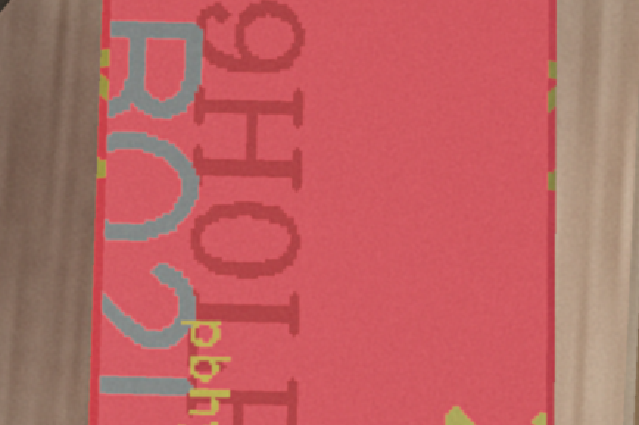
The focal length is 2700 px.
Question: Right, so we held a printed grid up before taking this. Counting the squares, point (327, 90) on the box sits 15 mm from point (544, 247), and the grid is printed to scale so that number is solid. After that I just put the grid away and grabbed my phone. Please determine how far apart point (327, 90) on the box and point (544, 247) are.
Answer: 15 mm

